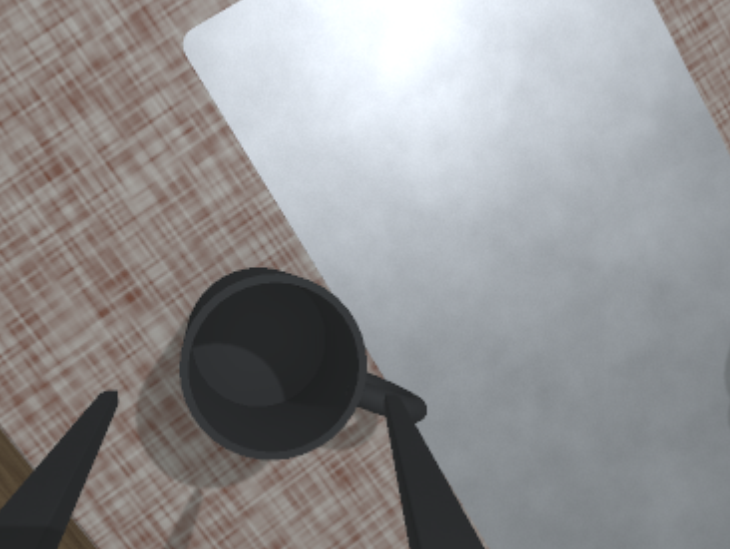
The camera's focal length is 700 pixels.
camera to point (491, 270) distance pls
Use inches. 13.4 inches
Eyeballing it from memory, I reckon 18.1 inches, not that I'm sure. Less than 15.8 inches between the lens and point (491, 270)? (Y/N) Y
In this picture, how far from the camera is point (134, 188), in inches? 11.9 inches
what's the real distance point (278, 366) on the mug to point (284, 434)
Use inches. 2.1 inches
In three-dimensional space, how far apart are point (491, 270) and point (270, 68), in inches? 5.5 inches
